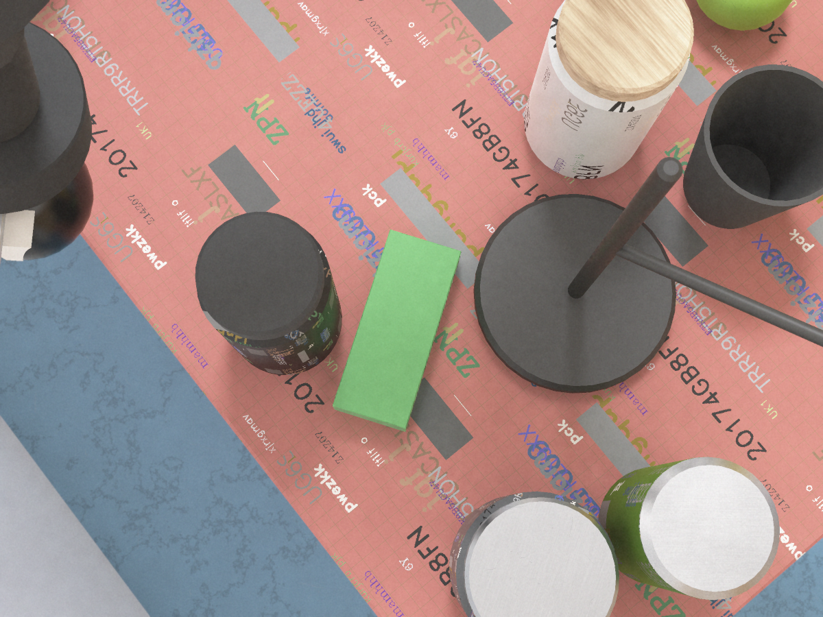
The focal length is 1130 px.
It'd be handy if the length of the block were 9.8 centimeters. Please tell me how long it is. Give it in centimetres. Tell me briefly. The true length of the block, not its pixel size, is 10.8 centimetres.
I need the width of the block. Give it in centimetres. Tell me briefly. The width across the block works out to 4.3 centimetres.
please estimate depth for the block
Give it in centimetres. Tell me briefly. The z-distance from the camera to the block is 64.1 centimetres.
